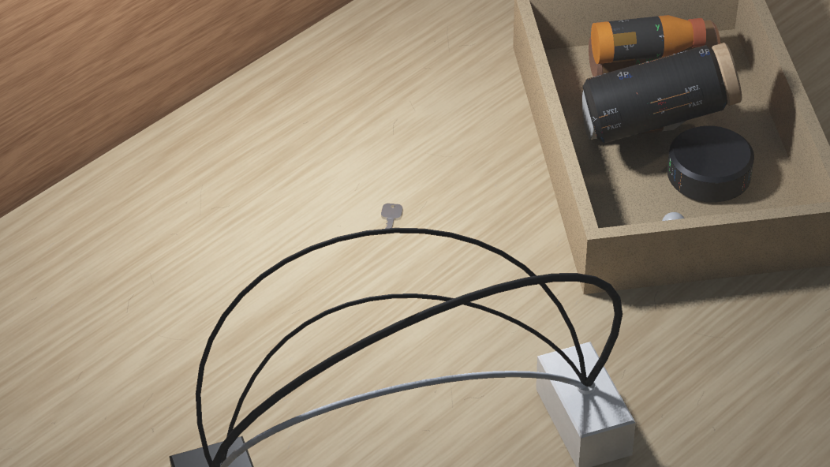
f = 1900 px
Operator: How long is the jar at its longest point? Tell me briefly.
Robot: About 0.15 m, I think.
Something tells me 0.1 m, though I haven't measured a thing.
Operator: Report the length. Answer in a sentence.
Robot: It comes to about 0.15 m.
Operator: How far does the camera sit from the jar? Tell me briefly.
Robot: 1.87 m, roughly.
